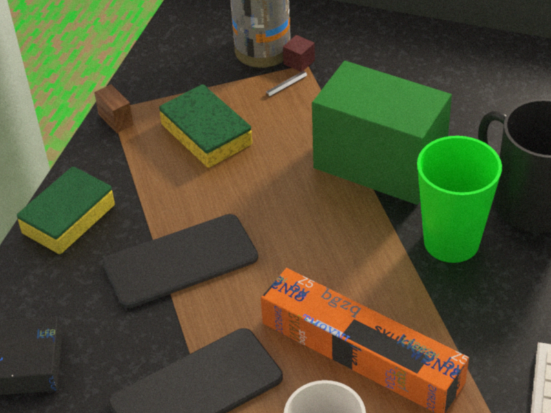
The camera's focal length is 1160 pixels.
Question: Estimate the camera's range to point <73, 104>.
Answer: ~2.545 meters

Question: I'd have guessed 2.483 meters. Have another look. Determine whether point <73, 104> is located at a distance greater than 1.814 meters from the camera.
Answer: yep

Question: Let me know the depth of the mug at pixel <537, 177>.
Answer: ~1.164 meters

